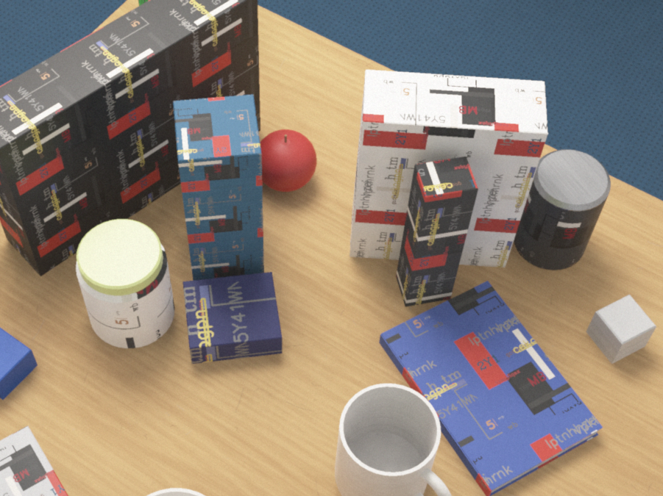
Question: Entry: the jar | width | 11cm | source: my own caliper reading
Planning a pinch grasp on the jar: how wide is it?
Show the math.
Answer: Real size = 11.0 cm (given)
No estimate is needed, so the answer is 11.0 cm.
